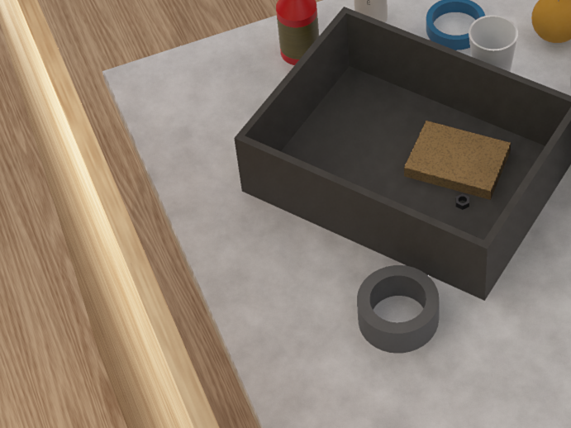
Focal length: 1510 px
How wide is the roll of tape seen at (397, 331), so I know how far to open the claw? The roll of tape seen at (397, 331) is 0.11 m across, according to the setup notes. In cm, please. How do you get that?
True size = 11.0 cm, as given
There's nothing to calculate: the width is 11.0 cm.
